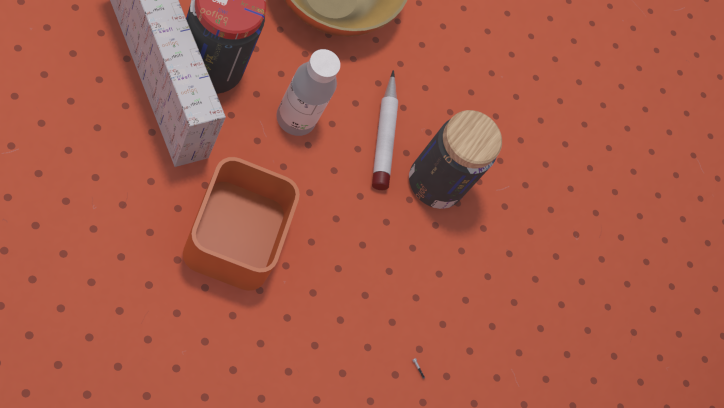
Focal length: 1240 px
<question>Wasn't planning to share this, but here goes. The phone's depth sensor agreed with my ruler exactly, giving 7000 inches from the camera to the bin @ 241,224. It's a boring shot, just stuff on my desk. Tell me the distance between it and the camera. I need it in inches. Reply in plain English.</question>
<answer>7000 inches can't be right. It looks like about 48.7 inches.</answer>
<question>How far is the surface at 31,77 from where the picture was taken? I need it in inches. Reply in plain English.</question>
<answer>That's 48.7 inches.</answer>
